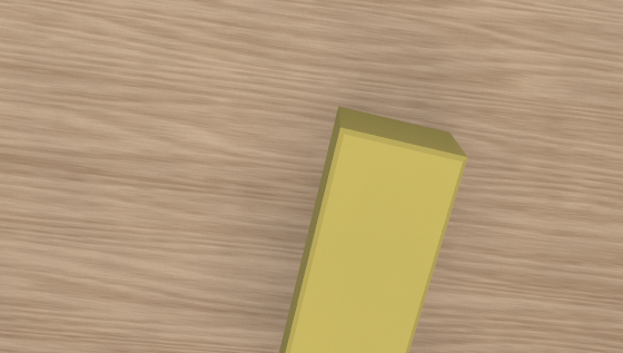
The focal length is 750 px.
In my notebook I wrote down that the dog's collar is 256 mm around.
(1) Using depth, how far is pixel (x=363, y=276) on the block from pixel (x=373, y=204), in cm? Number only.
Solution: 2.4
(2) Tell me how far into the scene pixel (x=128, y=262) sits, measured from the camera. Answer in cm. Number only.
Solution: 27.3
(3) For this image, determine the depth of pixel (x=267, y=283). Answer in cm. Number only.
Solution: 27.5
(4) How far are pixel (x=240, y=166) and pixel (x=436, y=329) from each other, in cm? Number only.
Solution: 9.5
